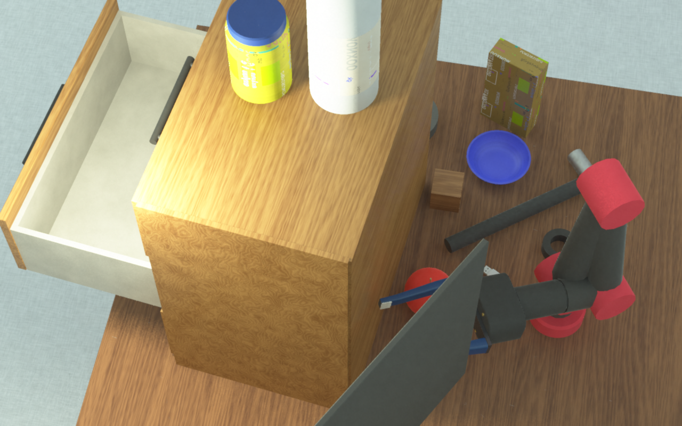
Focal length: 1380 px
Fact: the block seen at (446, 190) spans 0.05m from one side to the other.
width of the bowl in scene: 0.11m
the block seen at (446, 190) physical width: 0.05m
